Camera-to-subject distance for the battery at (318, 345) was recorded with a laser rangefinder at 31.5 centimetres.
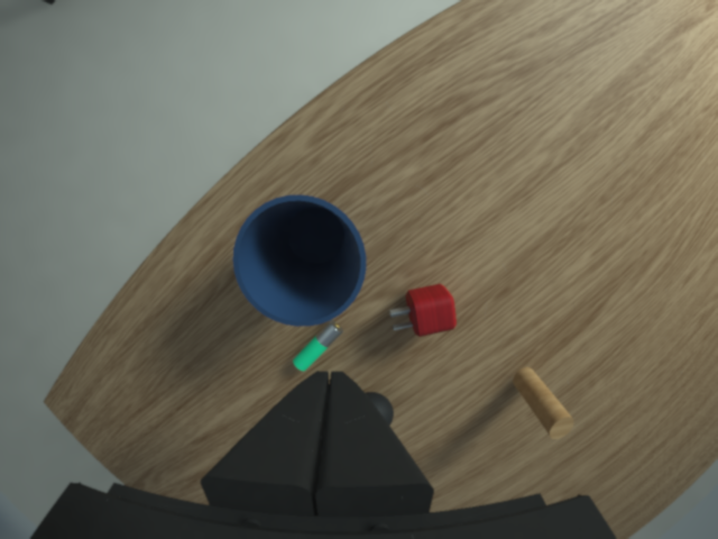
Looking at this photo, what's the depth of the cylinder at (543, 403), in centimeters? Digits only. 28.5
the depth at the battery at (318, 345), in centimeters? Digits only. 31.5
